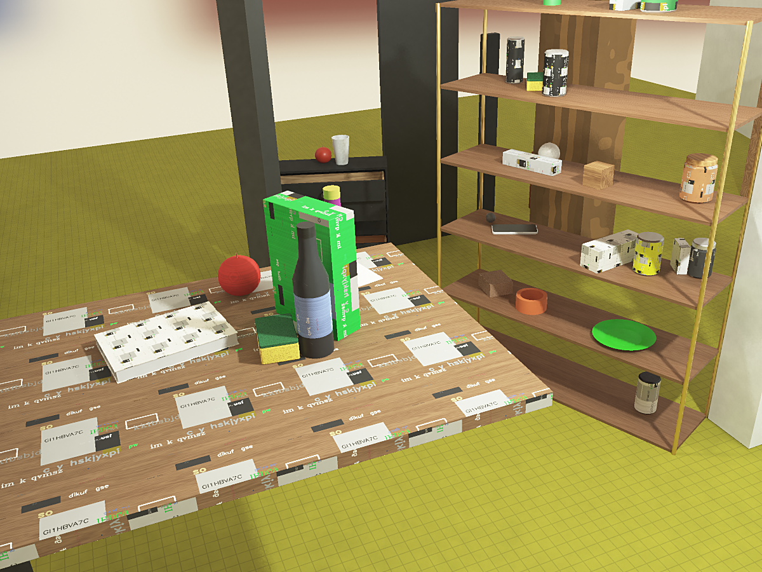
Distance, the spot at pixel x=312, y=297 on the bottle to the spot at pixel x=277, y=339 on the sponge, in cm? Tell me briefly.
10.3 cm
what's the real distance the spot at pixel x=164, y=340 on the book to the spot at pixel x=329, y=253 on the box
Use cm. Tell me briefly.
About 32.9 cm.
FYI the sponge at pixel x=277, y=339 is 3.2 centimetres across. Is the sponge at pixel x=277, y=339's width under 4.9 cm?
yes
